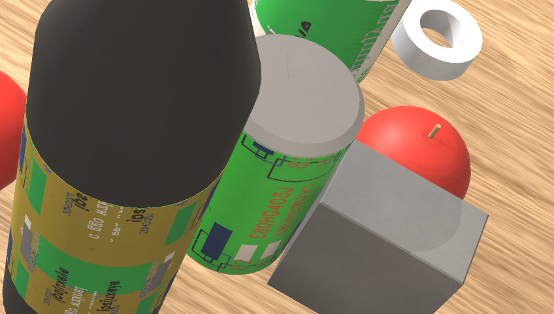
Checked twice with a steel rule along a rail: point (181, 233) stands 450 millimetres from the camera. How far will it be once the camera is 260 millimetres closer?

190 millimetres

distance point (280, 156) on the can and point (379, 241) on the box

84 millimetres

